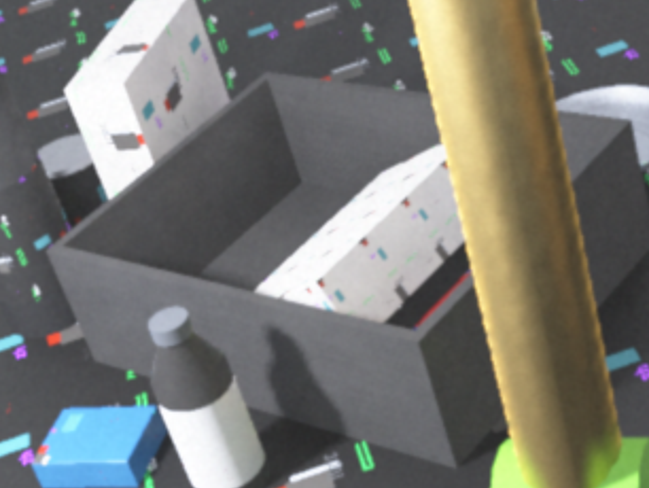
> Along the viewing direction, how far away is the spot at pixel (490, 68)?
Its depth is about 869 mm.
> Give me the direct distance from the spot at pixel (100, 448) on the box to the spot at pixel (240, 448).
It comes to 139 mm.
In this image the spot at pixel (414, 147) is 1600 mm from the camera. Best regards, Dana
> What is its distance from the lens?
1600 mm, going by the figure you gave.
